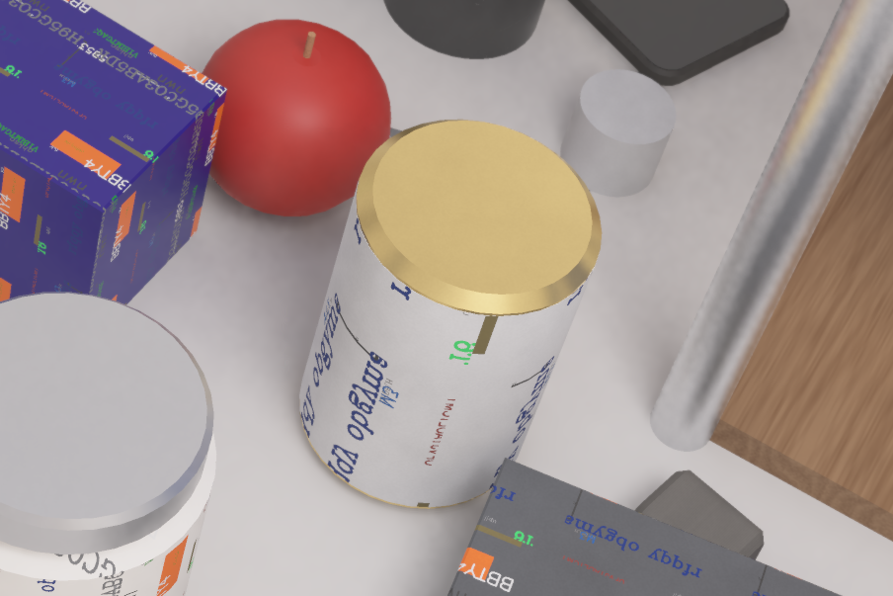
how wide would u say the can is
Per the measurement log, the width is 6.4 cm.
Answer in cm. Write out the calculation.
Actual span = 6.4 cm (as stated)
So the width is 6.4 cm.
